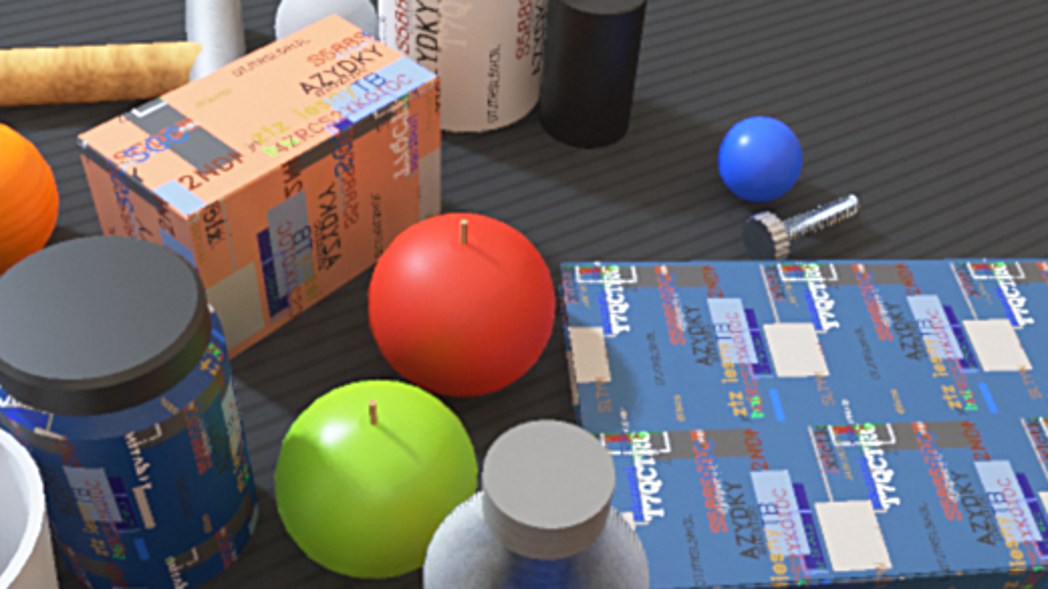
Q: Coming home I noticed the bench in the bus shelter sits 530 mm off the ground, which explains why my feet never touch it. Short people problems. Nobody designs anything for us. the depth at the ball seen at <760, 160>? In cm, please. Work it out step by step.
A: True size ≈ 3.9 cm
Edge pixels: (731, 131), (790, 189)
Apparent size = √((790 − 731)² + (189 − 131)²) = 83 px
Focal length ≈ 1150 px
Depth = focal length × true size / apparent size = 1150 × 3.9 / 83 = 54.0 cm
